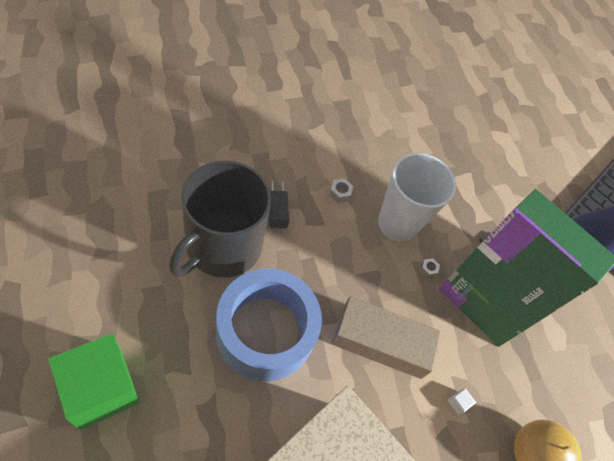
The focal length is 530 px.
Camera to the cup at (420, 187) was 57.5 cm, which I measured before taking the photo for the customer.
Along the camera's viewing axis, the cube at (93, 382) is 42.1 cm out.
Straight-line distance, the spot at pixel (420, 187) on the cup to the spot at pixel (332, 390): 23.2 cm.
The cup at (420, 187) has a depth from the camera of 57.5 cm.
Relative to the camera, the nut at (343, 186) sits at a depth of 60.9 cm.
